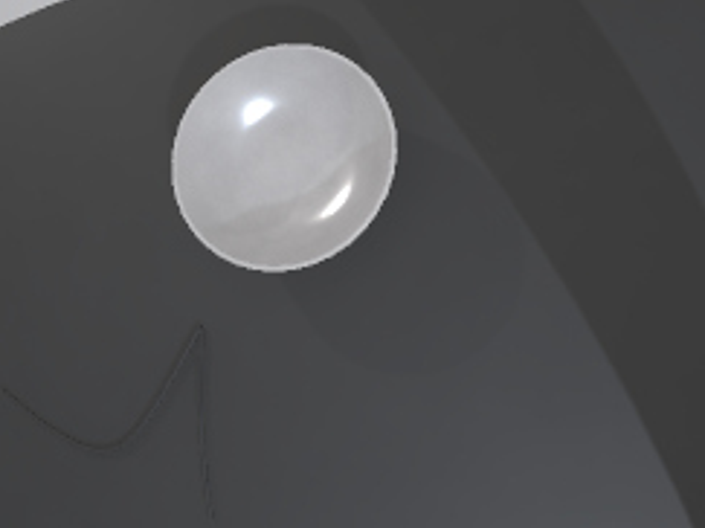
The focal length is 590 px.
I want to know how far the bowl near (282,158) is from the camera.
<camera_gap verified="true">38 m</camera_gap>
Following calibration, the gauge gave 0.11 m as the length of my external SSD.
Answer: That 38 m doesn't fit this picture. I'd estimate 0.41 m.
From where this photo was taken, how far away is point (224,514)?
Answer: 0.42 m.
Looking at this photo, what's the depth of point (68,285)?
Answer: 0.44 m.
